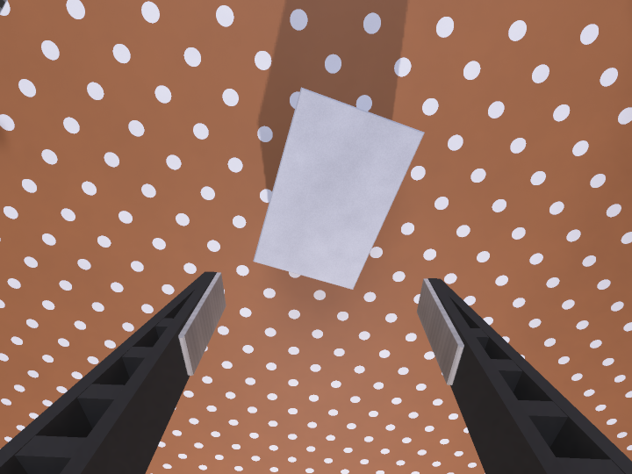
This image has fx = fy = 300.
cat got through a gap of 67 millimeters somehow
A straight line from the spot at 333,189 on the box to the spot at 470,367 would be 142 millimeters long.
